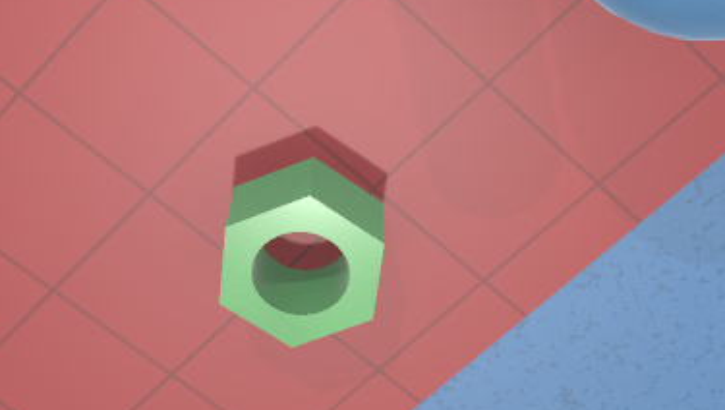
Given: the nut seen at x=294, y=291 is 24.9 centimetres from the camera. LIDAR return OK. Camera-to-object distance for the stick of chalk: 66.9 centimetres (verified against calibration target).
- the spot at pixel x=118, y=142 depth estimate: 24.1 centimetres
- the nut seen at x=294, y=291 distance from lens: 24.9 centimetres
